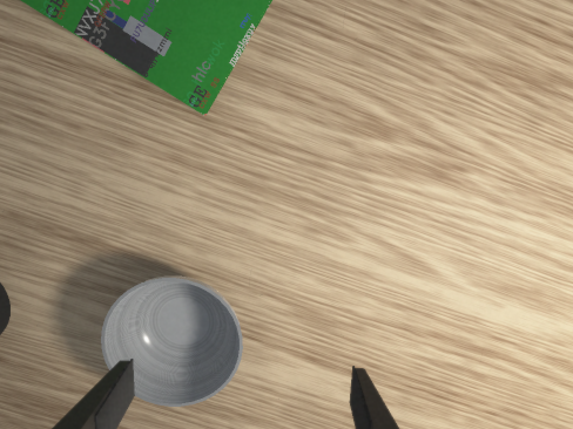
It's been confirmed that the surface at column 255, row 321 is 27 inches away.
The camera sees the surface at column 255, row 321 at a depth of 27 inches.
